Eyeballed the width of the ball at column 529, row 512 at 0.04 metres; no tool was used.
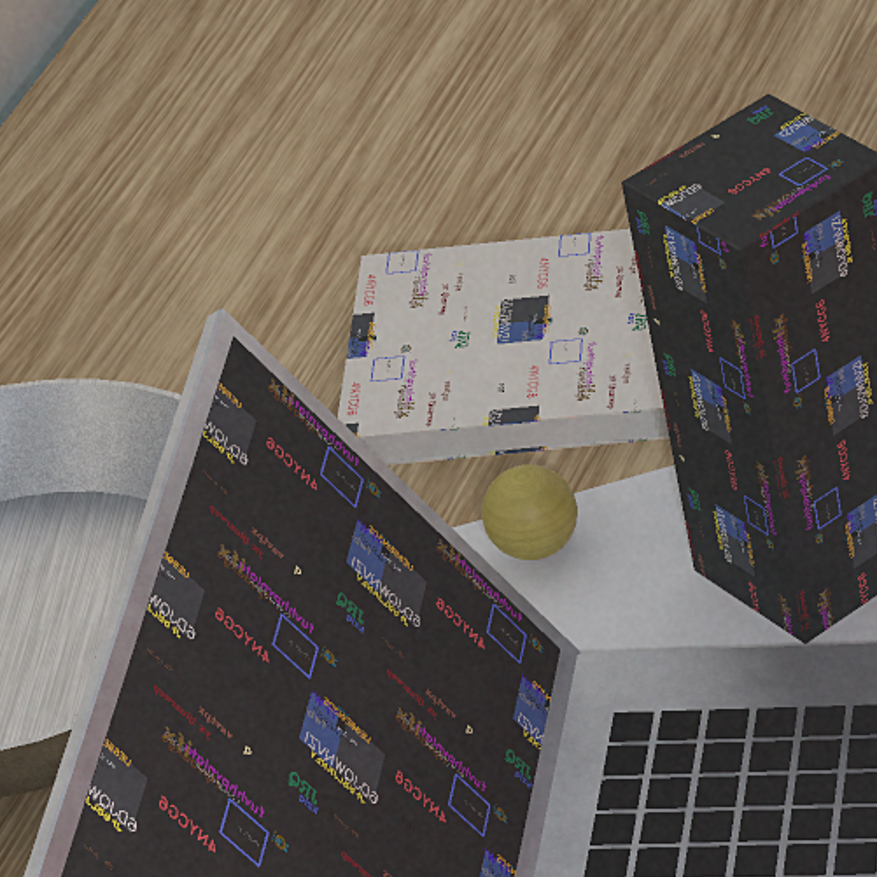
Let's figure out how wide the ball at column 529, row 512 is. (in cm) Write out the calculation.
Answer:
Depth ≈ 165.2 cm
Edges: (482, 512), (576, 512)
Size in pixels = 576 − 482 = 94 px
Focal length ≈ 4010 px
Real size = depth × size in pixels ÷ focal length = 165.2 × 94 ÷ 4010 = 3.9 cm
